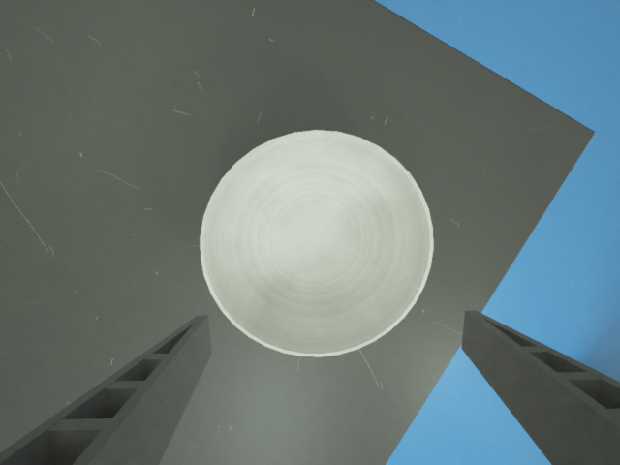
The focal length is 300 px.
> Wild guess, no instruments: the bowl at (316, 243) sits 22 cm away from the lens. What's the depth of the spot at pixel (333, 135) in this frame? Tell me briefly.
Looks like 22 cm.
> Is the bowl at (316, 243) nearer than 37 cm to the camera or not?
yes
